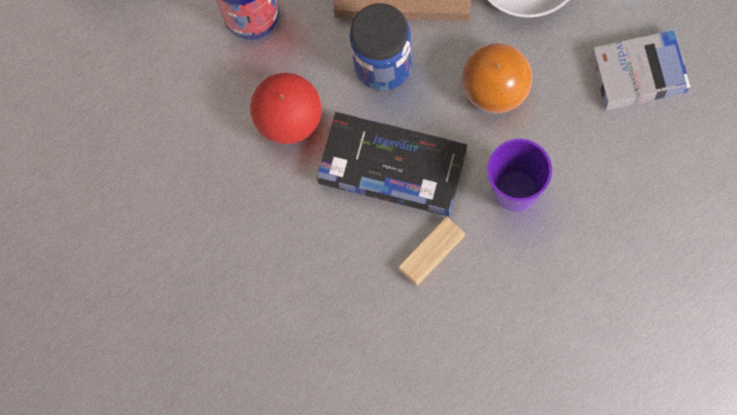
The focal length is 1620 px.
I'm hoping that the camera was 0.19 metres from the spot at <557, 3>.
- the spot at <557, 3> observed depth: 1.79 metres.
